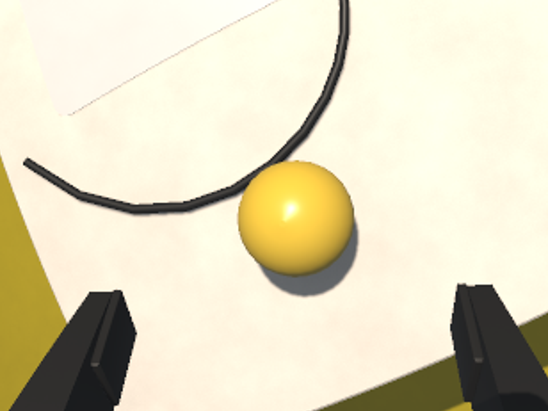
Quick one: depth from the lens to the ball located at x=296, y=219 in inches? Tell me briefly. Somewhere near 12.6 in.
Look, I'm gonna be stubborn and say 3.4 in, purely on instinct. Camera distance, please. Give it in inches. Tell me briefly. About 12.6 in from the camera.
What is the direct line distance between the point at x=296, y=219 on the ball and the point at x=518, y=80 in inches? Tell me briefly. About 6.4 in apart.
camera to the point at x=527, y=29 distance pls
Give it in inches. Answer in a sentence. It's 13.6 in away.
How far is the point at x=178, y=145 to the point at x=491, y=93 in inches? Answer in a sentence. I get 8 in.
